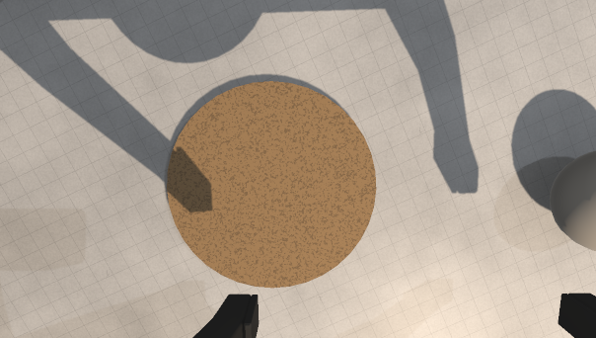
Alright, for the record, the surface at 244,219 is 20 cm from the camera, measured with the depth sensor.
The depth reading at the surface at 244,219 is 20 cm.
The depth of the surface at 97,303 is 21 cm.
